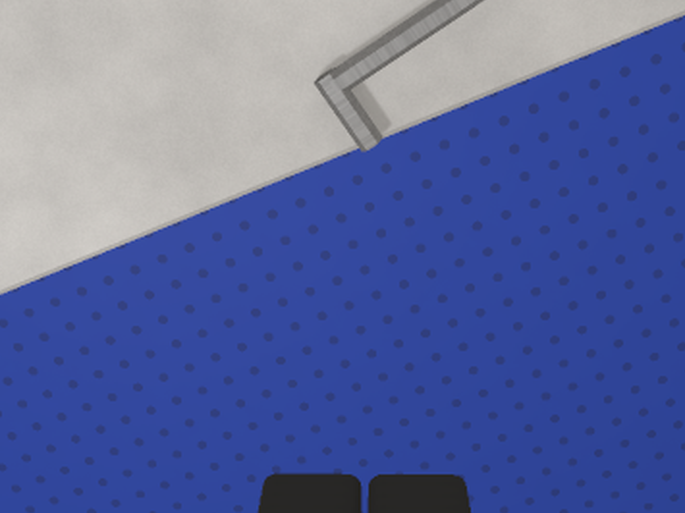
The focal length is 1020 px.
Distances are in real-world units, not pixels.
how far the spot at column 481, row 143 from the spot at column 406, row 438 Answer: Approximately 0.342 m
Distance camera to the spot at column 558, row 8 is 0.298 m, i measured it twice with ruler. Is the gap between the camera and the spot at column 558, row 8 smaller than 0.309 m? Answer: Yes
